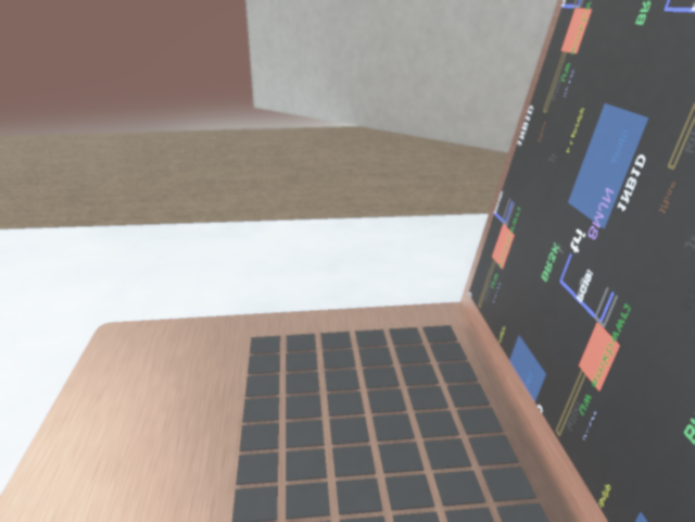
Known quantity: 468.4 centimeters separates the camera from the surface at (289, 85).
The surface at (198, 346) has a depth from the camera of 33.2 centimeters.
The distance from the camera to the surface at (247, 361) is 31.7 centimeters.
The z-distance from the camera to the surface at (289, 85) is 468.4 centimeters.
